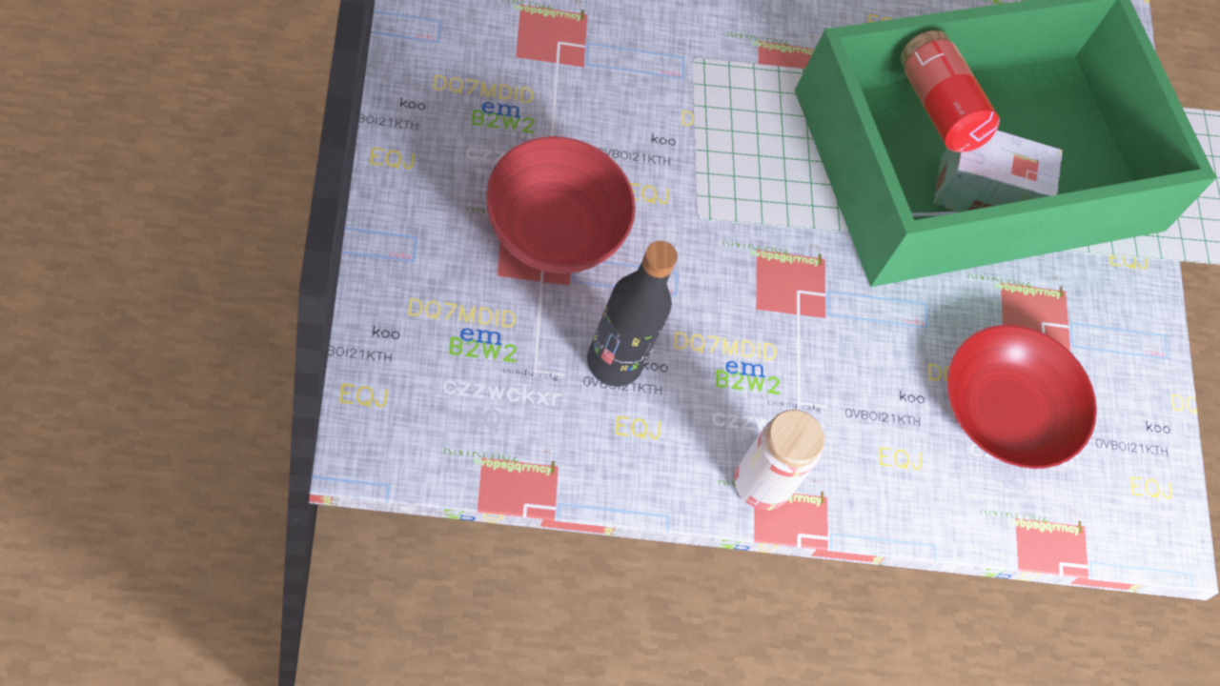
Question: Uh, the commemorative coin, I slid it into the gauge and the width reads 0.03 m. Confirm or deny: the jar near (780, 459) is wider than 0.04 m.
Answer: yep

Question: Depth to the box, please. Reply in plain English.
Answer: The depth is 1.88 m.

